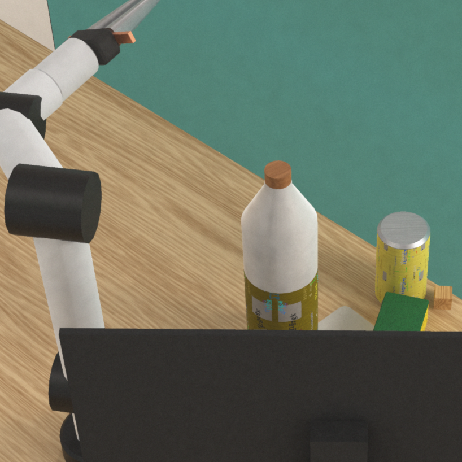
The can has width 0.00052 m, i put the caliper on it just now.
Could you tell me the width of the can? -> 0.00052 m can't be right. It looks like about 0.06 m.
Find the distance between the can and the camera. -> about 1.81 m
